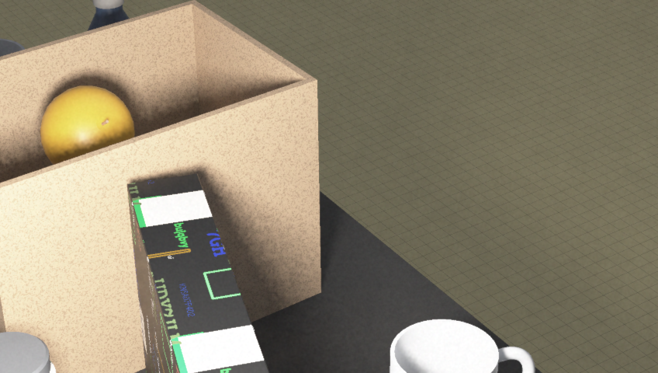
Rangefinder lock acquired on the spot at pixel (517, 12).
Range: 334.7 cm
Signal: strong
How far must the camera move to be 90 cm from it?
244.7 cm

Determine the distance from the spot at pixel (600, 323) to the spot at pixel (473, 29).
110.7 cm

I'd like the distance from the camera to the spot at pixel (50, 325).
111 cm

